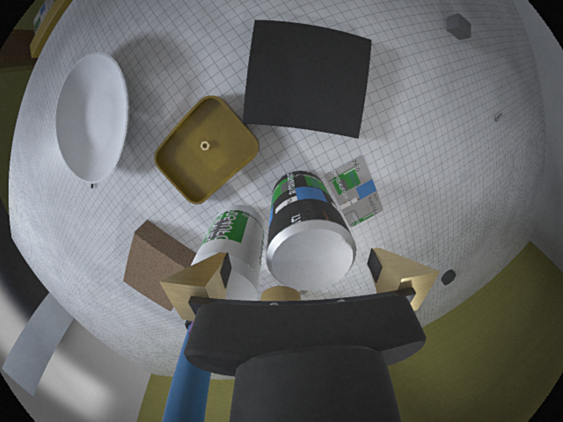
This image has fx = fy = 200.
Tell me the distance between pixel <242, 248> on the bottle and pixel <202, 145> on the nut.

The distance is about 0.12 m.

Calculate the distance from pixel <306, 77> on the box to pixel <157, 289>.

It's about 0.37 m.

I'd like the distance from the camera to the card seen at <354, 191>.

It's roughly 0.24 m from the lens.

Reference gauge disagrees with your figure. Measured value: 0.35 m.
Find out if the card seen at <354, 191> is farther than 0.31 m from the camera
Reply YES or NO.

YES

